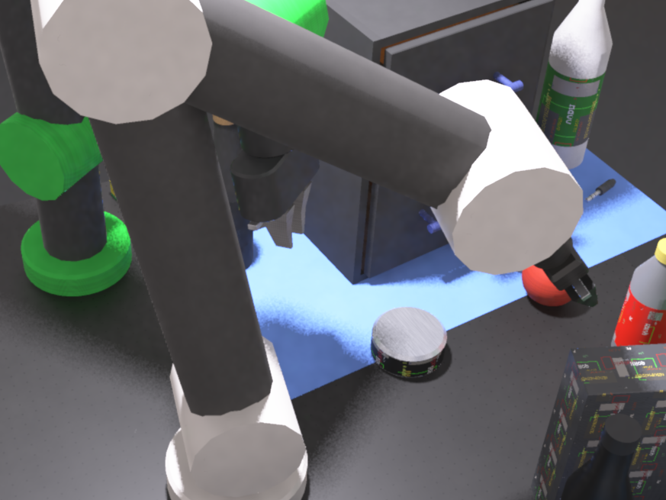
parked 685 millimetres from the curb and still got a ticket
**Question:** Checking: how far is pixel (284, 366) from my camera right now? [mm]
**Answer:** 1234 millimetres.

